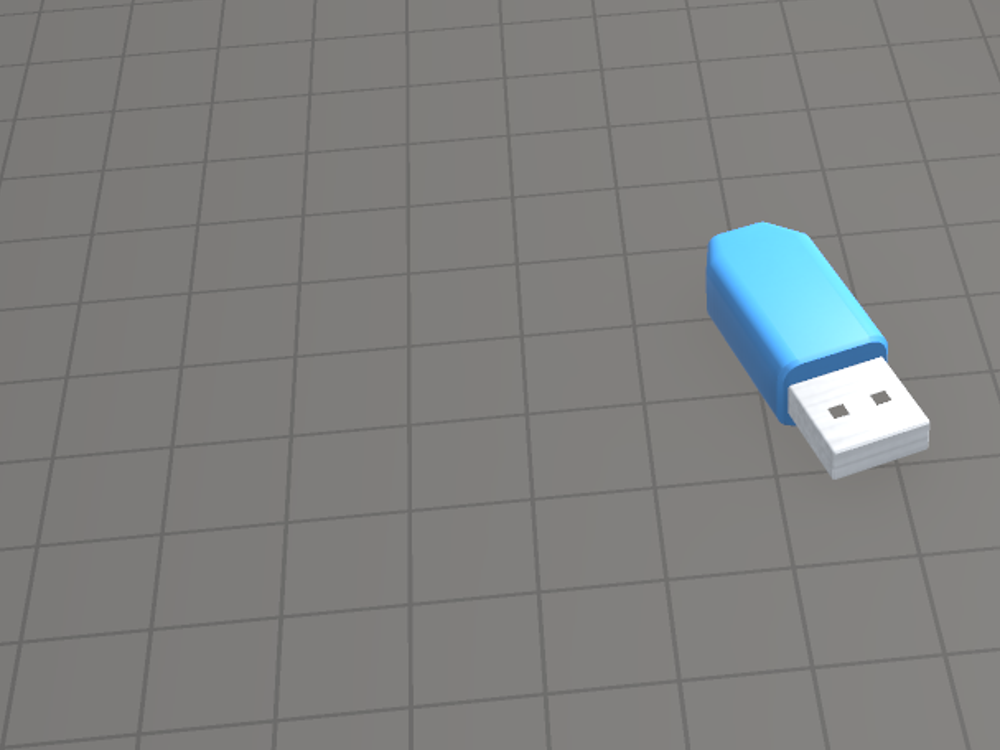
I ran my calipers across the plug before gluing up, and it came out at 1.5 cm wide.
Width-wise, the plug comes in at 1.5 cm.
